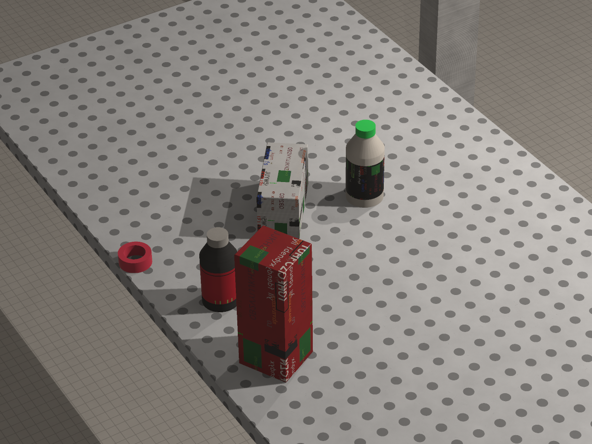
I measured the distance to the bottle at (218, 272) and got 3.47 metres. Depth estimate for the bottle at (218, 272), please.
3.47 metres
